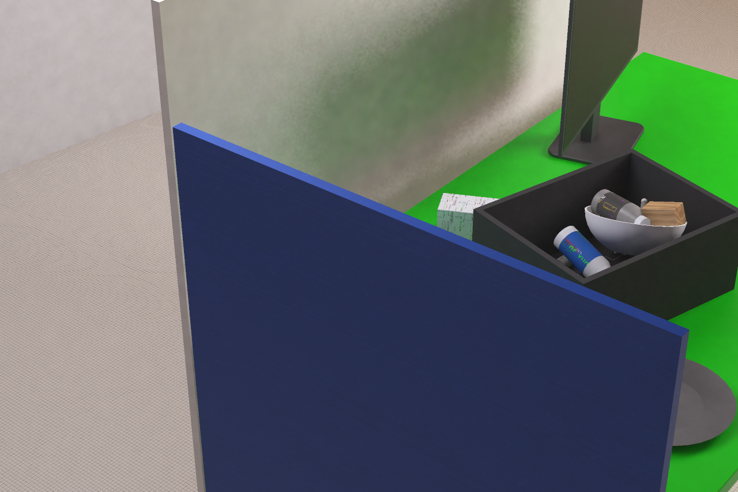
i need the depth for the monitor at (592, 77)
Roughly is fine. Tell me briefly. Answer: 3 m or so.
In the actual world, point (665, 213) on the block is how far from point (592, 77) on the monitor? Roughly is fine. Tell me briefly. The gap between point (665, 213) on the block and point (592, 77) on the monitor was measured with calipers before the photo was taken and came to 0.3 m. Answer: I get 0.3 m.
